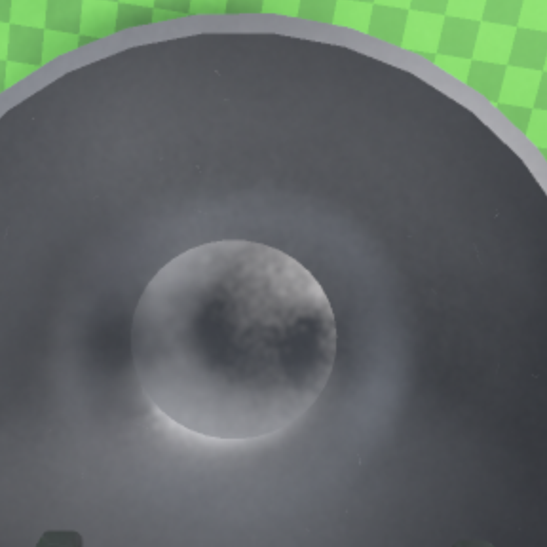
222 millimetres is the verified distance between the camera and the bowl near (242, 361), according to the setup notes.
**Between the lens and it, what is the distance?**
222 millimetres

